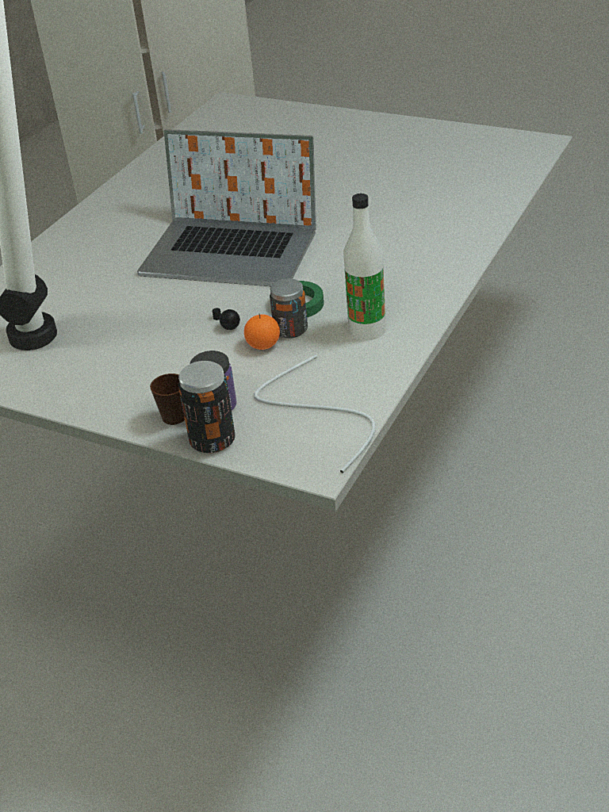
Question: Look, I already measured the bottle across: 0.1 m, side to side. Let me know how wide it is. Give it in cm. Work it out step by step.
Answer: Actual size = 10.0 cm (from the question)
Answer: 10.0 cm
